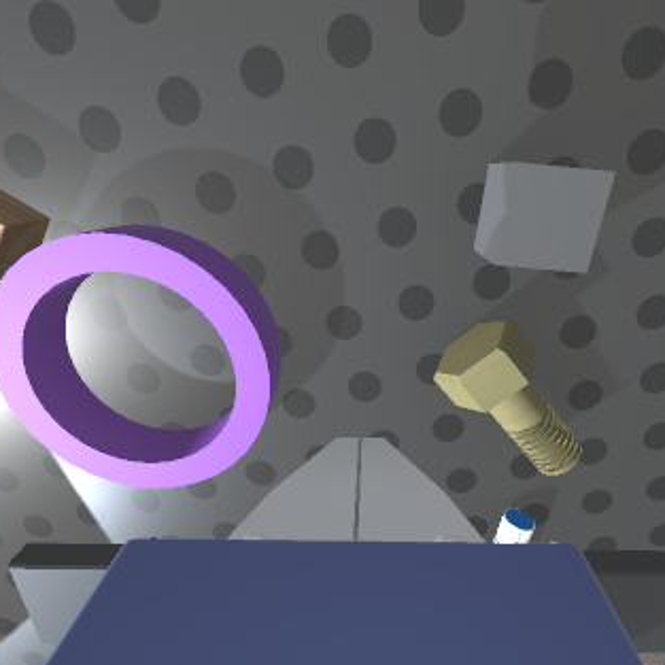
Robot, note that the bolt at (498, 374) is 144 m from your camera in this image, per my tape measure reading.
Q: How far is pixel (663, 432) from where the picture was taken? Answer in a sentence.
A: Pixel (663, 432) sits about 179 millimeters away.
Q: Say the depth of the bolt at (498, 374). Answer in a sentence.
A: Roughly 144 millimeters. The 144 m figure must have the wrong number or unit.
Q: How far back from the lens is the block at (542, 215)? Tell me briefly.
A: Close to 128 millimeters.
